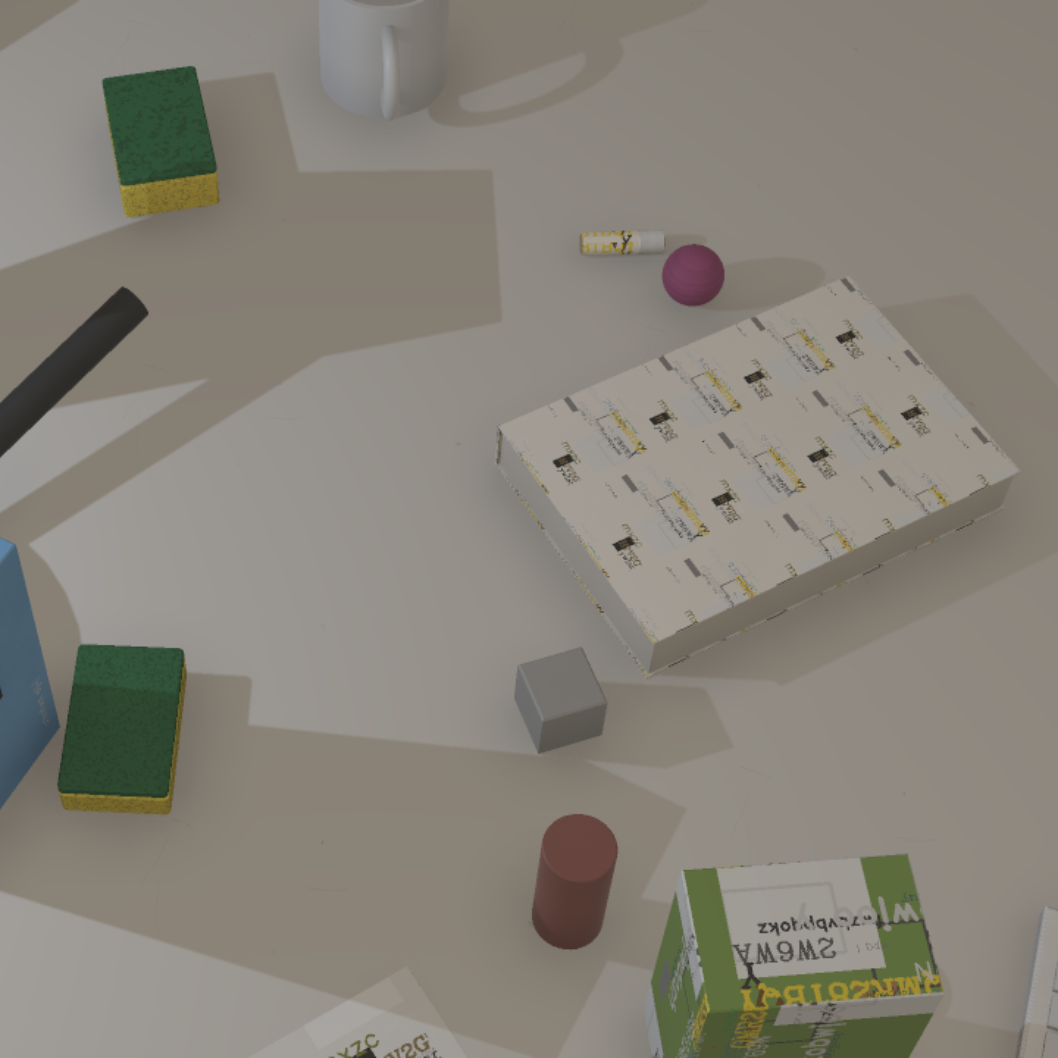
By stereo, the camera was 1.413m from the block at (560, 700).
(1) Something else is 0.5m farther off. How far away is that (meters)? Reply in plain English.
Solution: That comes to 1.913m.
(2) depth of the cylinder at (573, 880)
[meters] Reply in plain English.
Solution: 1.28m.
